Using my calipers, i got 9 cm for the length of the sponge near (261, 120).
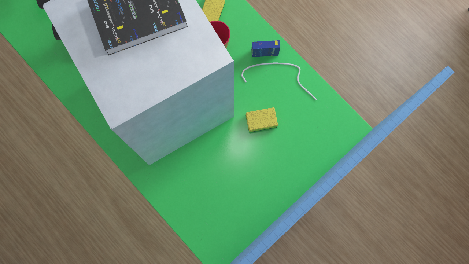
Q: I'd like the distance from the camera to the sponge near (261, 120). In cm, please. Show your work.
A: True size ≈ 9.0 cm (as stated)
Opposite edges: (247, 122), (276, 117)
Size in the image = √((276 − 247)² + (122 − 117)²) = 29 px
Focal length ≈ 530 px
Depth = focal length × true size / size in the image = 530 × 9.0 / 29 = 164.5 cm
